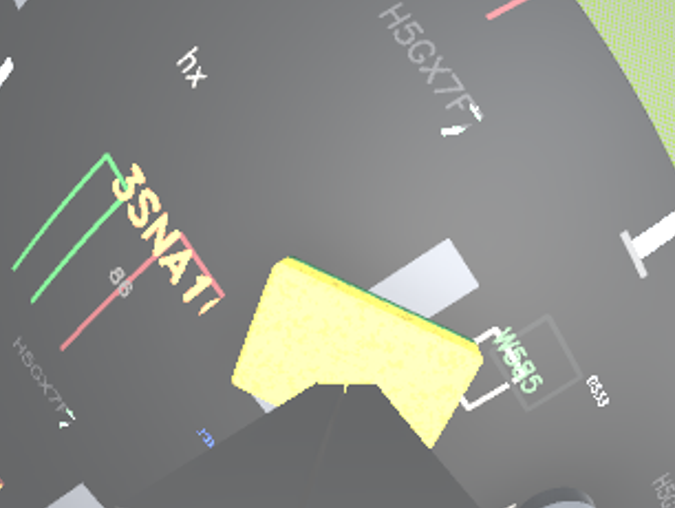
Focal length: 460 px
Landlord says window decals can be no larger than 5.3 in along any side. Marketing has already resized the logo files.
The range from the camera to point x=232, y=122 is 9.5 in.
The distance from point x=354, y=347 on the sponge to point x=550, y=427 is 5.2 in.
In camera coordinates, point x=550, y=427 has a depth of 9.5 in.
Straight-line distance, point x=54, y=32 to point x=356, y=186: 9.3 in.
